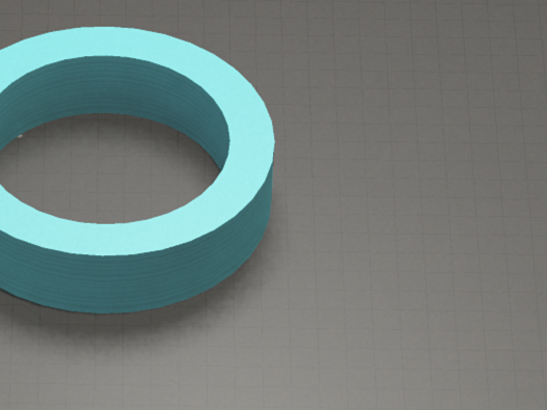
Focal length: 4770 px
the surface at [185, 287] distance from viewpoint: 4.7 feet
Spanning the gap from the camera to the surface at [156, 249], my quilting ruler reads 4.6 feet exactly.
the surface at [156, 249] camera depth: 4.6 feet
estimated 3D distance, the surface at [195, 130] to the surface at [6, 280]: 0.3 feet
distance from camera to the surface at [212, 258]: 4.6 feet
